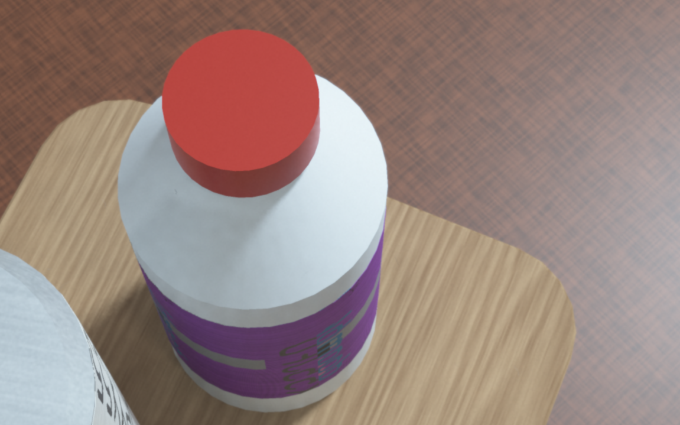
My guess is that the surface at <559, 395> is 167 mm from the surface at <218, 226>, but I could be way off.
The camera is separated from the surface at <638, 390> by 527 mm.
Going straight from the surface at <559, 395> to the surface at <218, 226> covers 281 mm.
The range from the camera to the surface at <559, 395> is 526 mm.
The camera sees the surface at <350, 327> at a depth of 330 mm.
